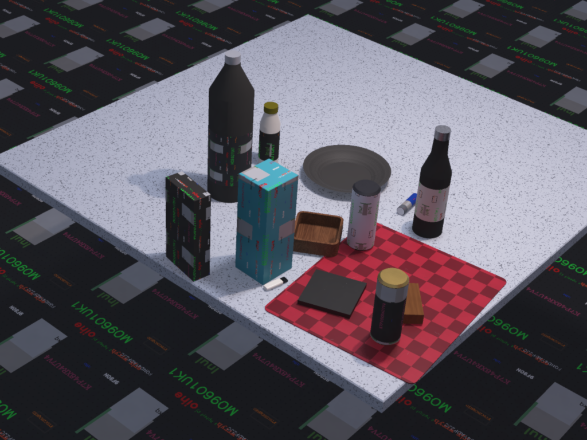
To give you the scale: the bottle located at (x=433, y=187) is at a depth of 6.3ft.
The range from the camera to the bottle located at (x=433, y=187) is 6.3ft.
